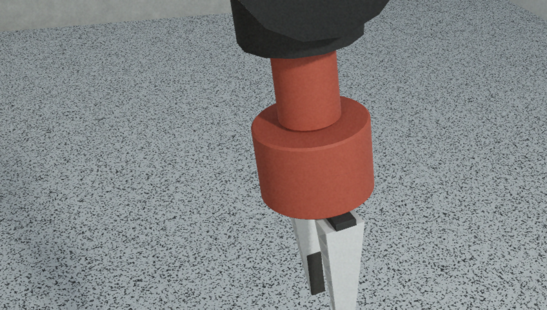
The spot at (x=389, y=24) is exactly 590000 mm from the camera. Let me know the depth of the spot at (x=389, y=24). 590000 mm can't be right. It looks like about 3749 mm.
